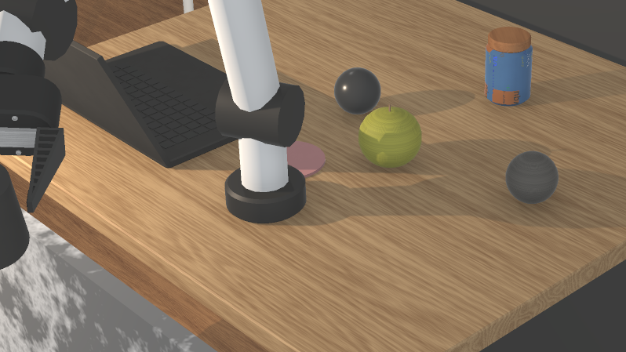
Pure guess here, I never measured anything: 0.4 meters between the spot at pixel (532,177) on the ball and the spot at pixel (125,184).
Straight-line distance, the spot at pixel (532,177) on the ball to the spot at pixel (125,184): 0.53 meters.
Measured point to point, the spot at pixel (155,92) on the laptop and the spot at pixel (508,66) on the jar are 0.51 meters apart.
